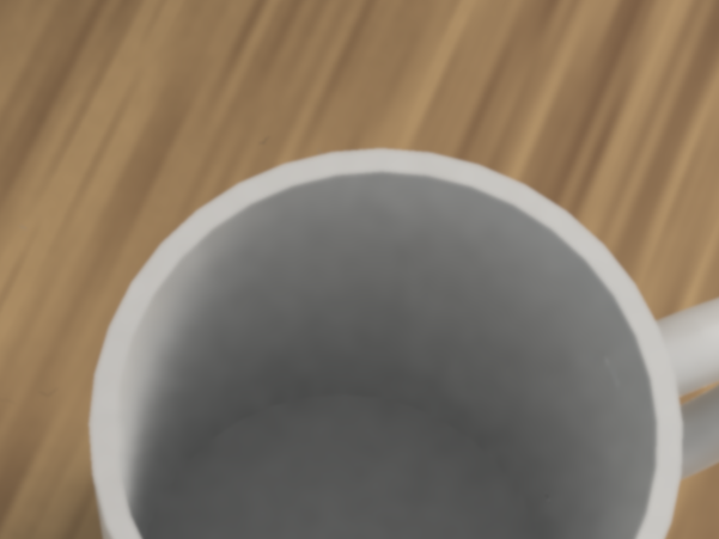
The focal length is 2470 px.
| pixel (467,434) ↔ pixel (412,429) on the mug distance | 9 mm |
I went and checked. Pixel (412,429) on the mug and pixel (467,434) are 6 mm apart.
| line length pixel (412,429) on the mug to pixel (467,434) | 6 mm |
